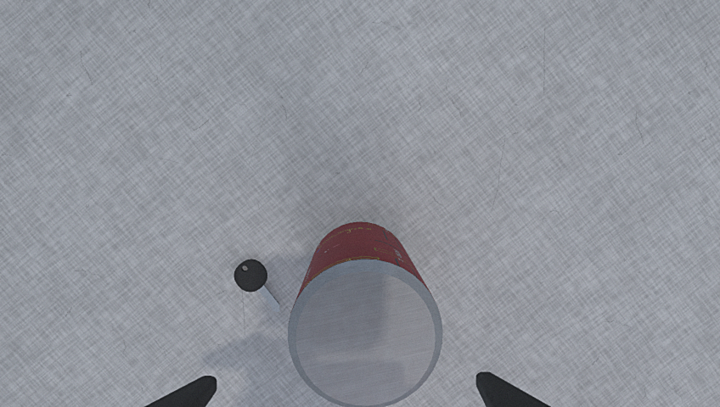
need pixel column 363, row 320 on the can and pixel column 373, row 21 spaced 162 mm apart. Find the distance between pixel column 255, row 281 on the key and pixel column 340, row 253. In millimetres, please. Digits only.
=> 119
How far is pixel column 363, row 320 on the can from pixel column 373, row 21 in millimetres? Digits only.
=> 198
